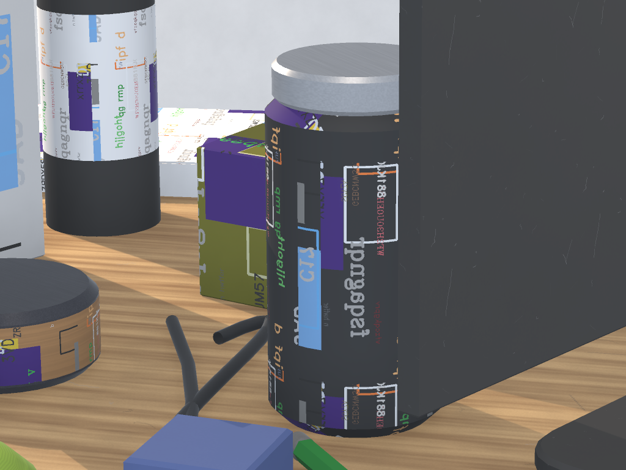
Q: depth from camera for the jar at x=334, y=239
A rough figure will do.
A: ~0.84 m
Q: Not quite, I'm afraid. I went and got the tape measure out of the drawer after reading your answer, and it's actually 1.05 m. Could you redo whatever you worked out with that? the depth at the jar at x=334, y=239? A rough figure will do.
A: 1.05 m
